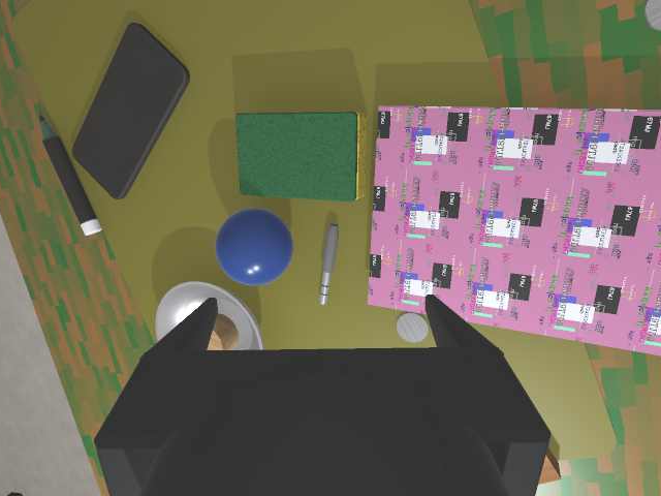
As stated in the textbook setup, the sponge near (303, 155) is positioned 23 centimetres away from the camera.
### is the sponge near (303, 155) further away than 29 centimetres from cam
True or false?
false

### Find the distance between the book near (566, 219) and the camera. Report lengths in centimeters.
20.1 centimetres

